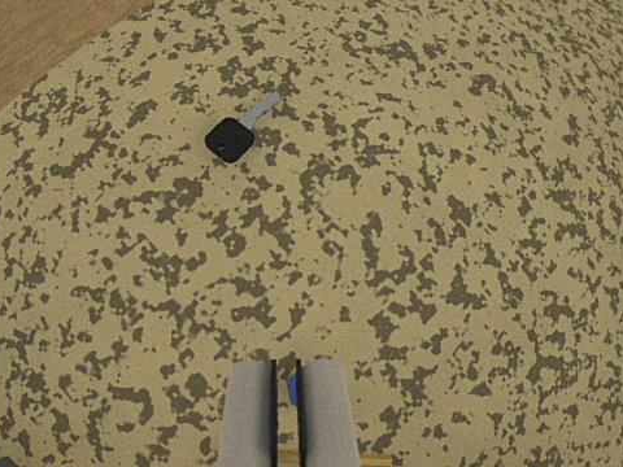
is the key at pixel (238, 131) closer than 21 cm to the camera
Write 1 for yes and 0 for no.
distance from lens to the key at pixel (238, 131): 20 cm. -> 1
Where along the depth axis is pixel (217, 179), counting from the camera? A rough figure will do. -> 19 cm
